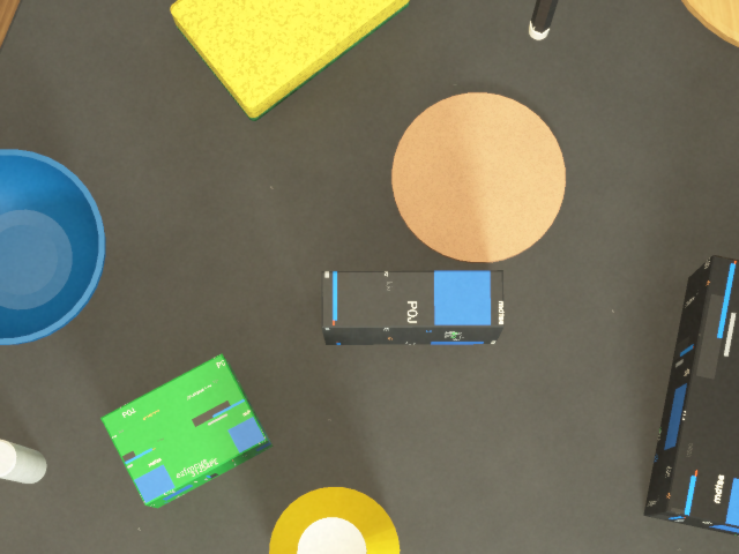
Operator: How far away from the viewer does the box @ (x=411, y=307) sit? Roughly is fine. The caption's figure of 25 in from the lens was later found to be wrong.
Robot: Looks like 33 in.
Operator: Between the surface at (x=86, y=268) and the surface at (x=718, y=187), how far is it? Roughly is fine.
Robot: Looks like 13 in.
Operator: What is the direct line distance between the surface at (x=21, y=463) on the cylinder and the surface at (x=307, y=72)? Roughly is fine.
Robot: Around 10 in.
